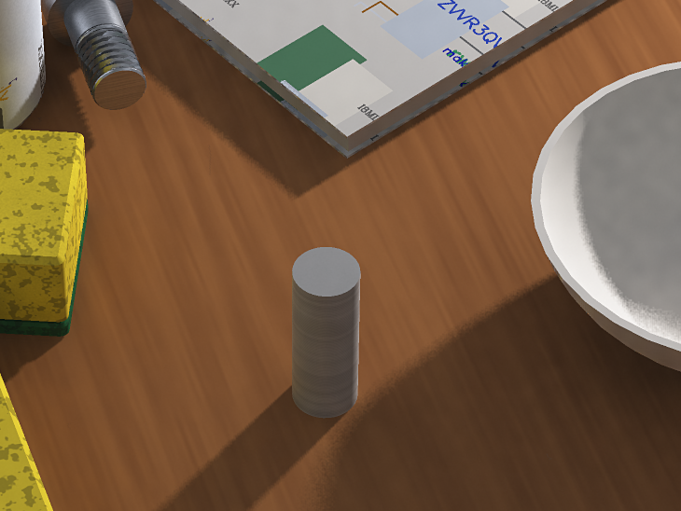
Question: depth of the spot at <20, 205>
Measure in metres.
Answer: around 1.126 m

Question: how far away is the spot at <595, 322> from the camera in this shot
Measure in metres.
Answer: around 1.143 m

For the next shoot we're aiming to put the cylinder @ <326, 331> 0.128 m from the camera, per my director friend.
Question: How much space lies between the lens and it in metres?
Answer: around 1.083 m

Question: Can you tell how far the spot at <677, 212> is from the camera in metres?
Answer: around 1.171 m

